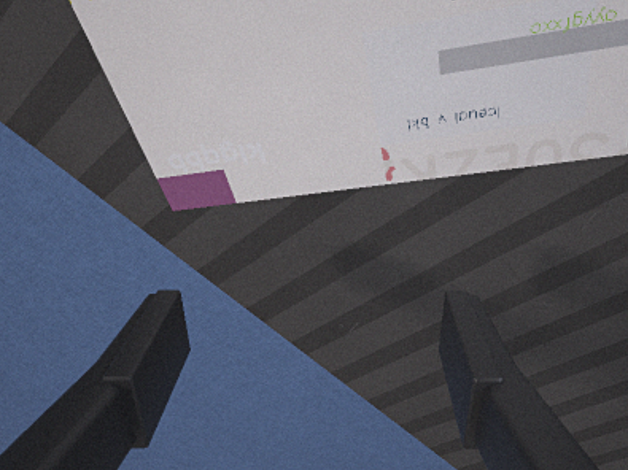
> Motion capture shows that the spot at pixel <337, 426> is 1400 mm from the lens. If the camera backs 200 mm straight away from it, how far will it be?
That would be 1600 mm.
